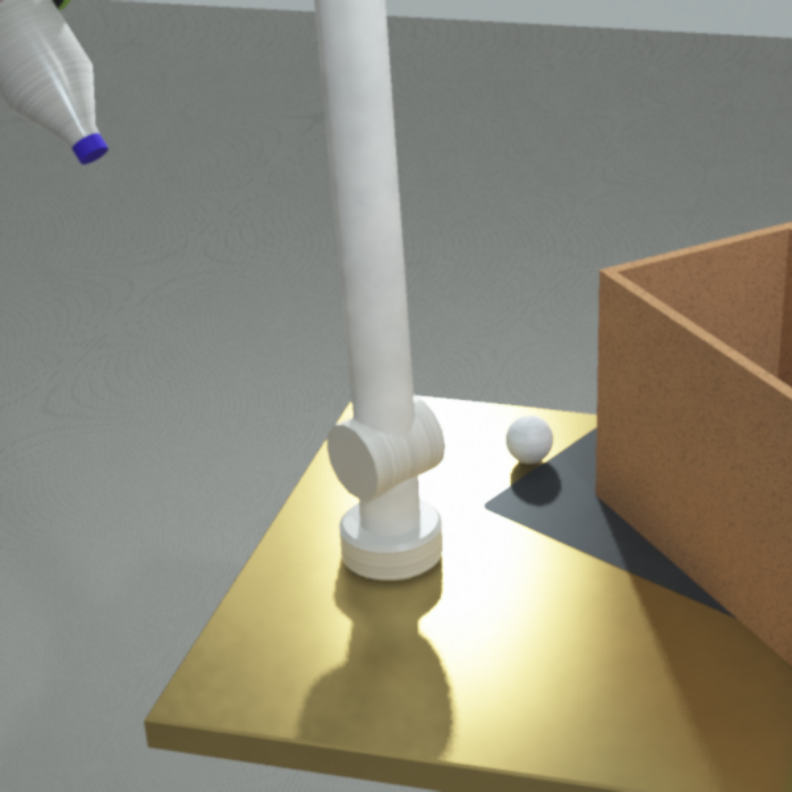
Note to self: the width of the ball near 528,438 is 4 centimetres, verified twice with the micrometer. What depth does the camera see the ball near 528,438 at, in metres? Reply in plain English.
Depth: 1.3 metres.
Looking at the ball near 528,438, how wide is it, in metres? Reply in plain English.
The answer is 0.04 metres.
